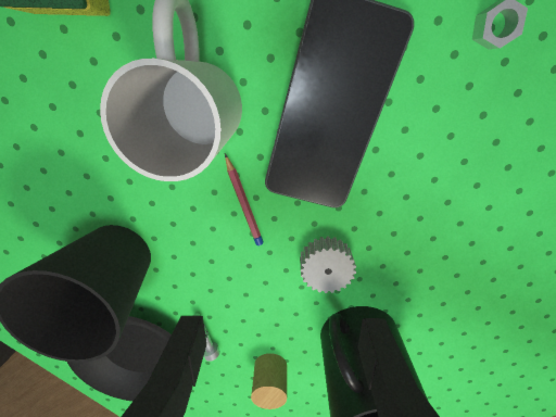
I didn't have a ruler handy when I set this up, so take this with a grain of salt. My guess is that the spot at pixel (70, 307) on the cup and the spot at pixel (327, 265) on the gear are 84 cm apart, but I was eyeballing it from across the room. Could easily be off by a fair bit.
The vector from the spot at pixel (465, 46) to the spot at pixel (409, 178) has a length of 10.4 cm.
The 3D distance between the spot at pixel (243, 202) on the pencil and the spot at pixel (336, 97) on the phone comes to 11.6 cm.
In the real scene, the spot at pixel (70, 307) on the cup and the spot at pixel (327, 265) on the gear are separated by 23.7 cm, point to point.
